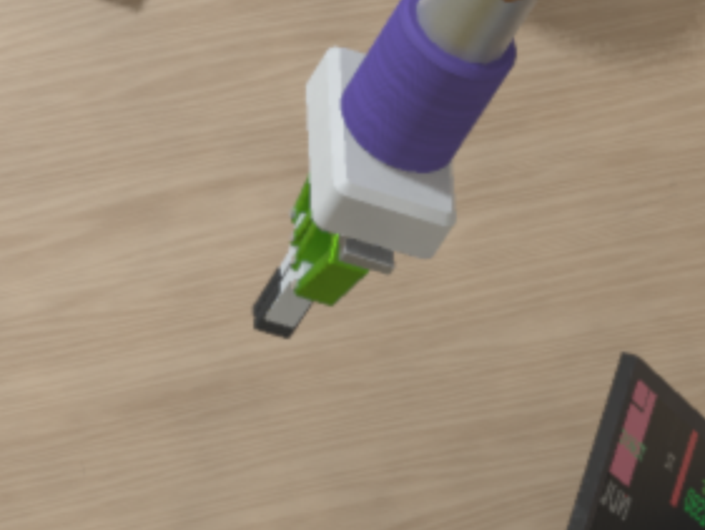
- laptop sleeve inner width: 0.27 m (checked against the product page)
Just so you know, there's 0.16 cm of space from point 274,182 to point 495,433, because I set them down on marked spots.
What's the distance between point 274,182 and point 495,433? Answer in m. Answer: I think there's been a mix-up: it looks like 0.16 m, not 0.16 cm.
